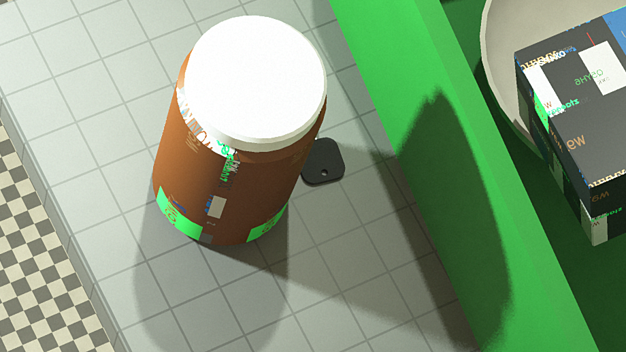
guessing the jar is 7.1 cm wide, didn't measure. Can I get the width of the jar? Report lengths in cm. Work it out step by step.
Distance from the camera ≈ 112.1 cm
Edges: (169, 110), (309, 150)
Size in the image = √((309 − 169)² + (150 − 110)²) = 146 px
Focal length ≈ 2150 px
Actual size = distance from the camera × size in the image ÷ focal length = 112.1 × 146 ÷ 2150 = 7.6 cm
